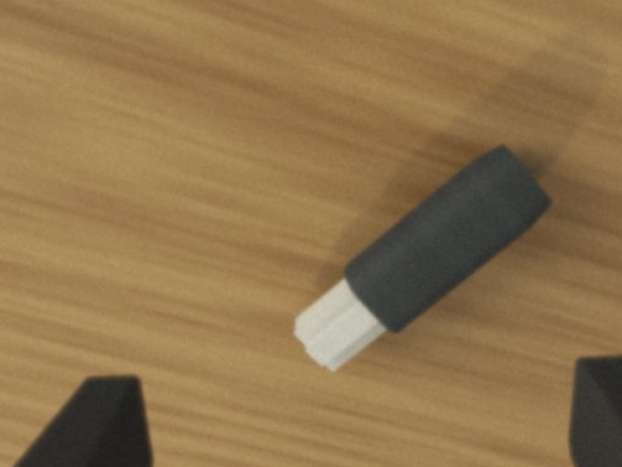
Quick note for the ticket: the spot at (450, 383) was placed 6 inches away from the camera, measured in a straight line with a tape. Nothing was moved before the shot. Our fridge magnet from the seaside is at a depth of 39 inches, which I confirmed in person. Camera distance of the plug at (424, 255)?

Seen from the camera, the plug at (424, 255) lies at a depth of 5 inches.

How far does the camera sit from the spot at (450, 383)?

The distance from the camera to the spot at (450, 383) is 6 inches.

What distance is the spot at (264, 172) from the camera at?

The camera is separated from the spot at (264, 172) by 5 inches.

